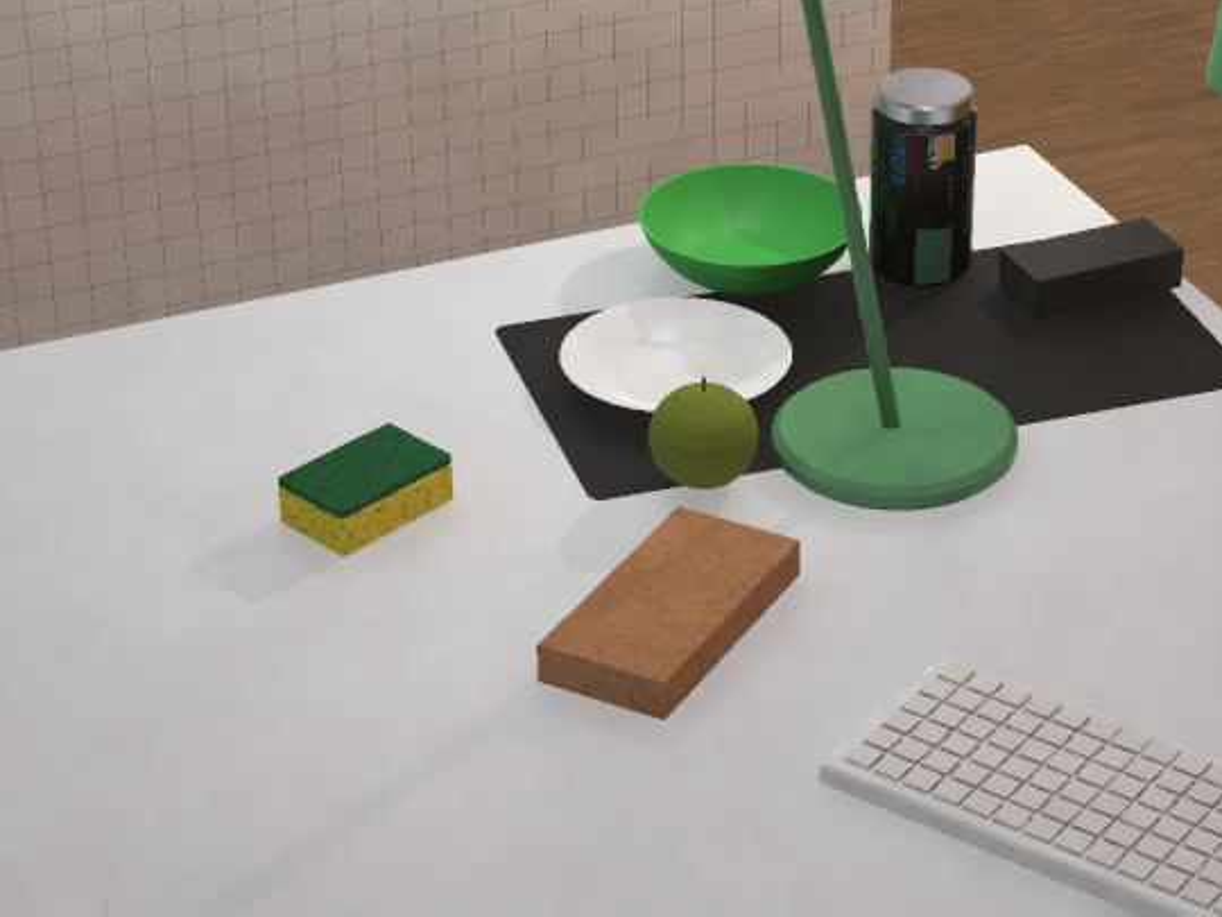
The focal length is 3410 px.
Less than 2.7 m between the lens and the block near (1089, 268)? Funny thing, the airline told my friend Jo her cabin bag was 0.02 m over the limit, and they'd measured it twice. Yes.
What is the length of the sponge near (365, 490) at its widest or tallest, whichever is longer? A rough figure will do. 0.1 m.
